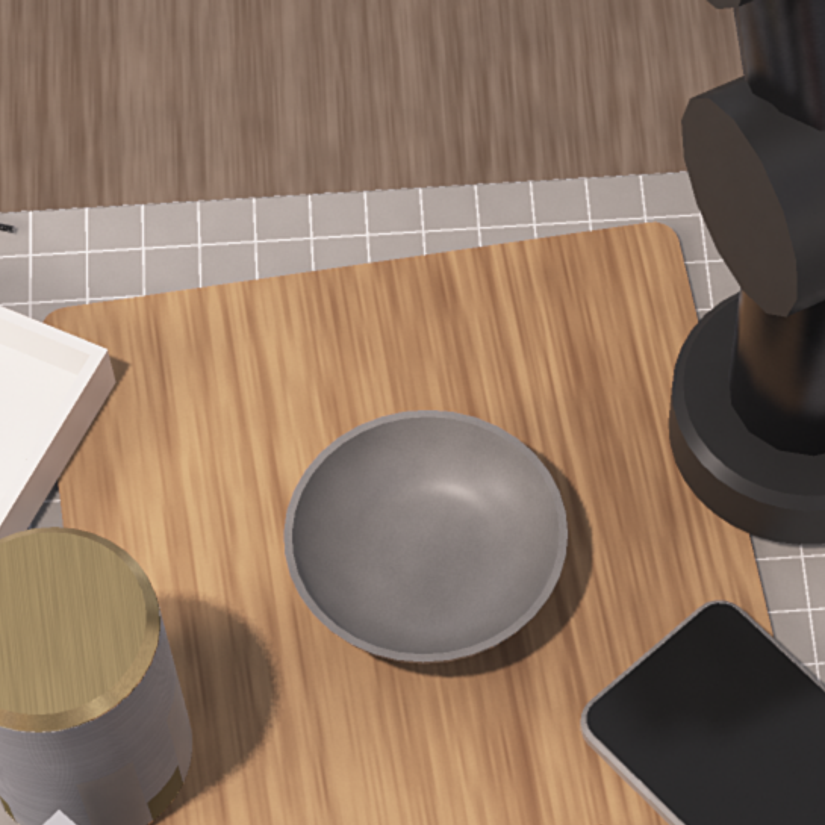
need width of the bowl 10.1 cm
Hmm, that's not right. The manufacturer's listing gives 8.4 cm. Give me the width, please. 8.4 cm
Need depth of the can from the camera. 74.4 cm
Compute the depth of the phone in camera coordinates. 82.2 cm
